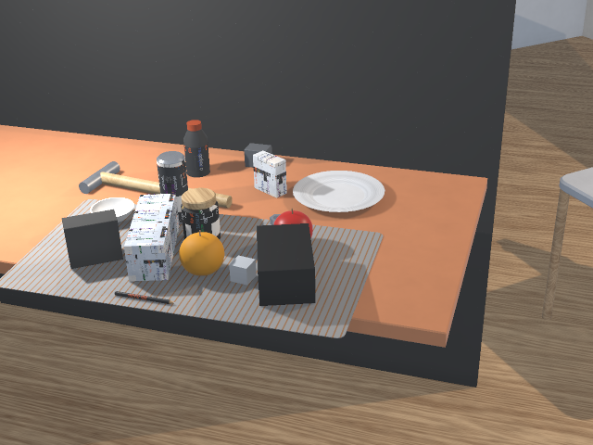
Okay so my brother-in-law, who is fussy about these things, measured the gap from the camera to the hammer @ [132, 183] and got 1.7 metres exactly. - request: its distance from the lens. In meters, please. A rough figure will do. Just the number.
1.7
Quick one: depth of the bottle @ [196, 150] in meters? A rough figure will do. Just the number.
1.7
